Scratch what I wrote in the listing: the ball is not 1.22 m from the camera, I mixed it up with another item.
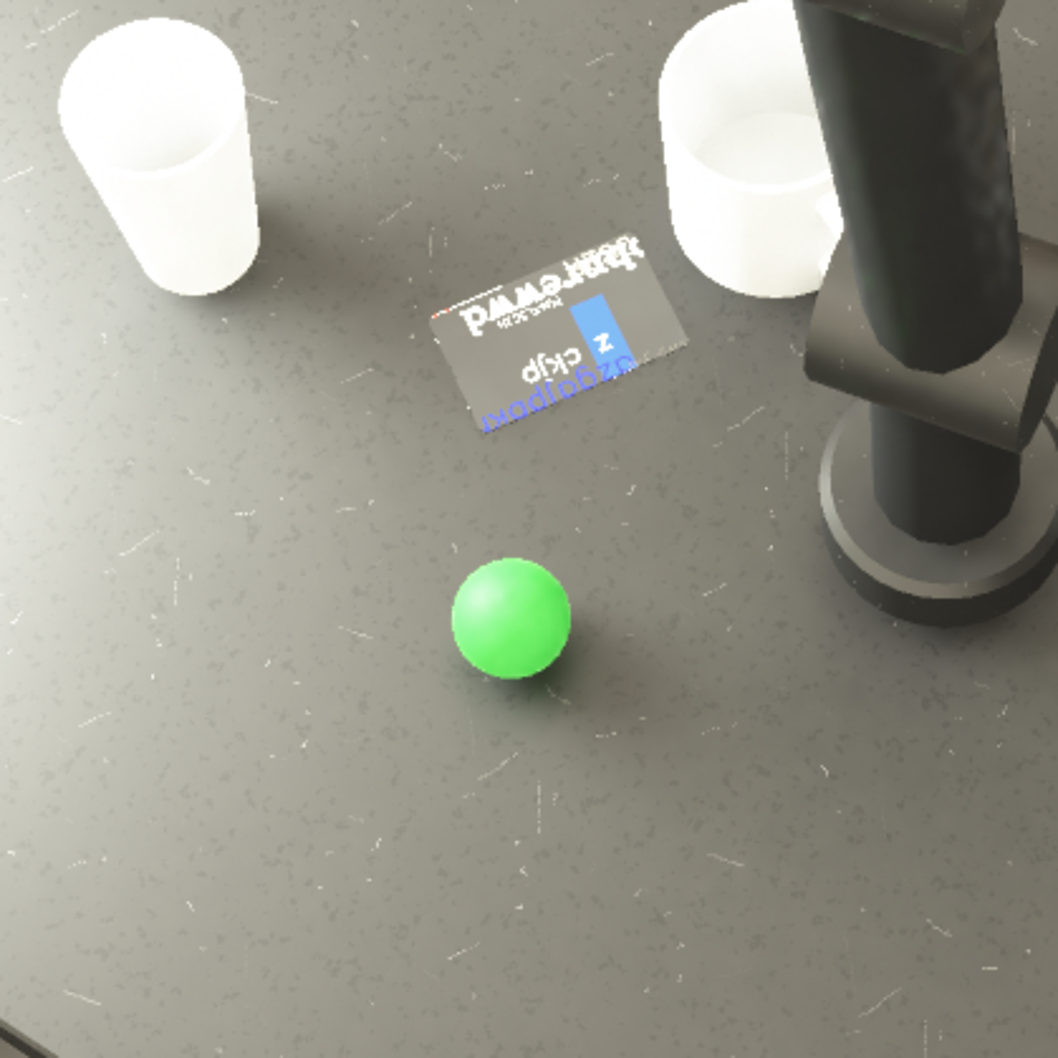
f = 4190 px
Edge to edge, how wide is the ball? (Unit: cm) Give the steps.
Depth ~ 150.1 cm
Endpoints: (470, 659), (552, 577)
Apparent span = sqrt((552 - 470)**2 + (659 - 577)**2) = 116 px
True span = depth * apparent span / focal length = 150.1 * 116 / 4190 = 4.2 cm
